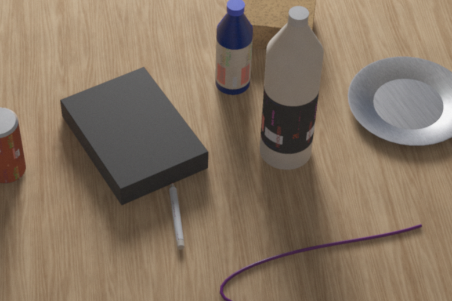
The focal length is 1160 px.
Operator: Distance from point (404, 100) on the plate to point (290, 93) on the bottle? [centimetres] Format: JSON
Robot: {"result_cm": 32}
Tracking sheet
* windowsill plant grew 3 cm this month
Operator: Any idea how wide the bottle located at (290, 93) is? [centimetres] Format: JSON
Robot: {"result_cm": 9}
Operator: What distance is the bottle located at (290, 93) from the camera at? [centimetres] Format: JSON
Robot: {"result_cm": 180}
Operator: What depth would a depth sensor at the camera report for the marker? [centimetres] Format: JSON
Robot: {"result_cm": 187}
